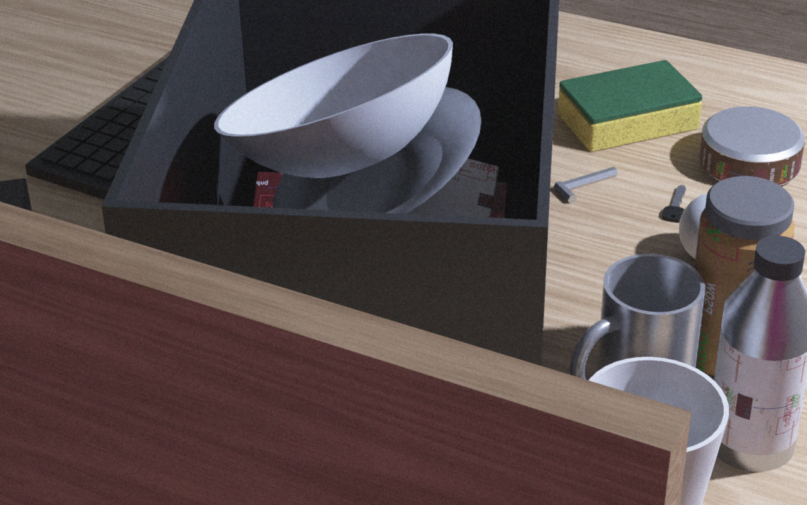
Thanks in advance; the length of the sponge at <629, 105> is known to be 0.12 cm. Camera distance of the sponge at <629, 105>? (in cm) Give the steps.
0.12 cm can't be right, so I'll go by the picture.
True span ≈ 12.1 cm
Edges: (562, 118), (699, 91)
Apparent span = √((699 − 562)² + (118 − 91)²) = 140 px
Focal length ≈ 1580 px
Distance = focal length × true span / apparent span = 1580 × 12.1 / 140 = 136.6 cm
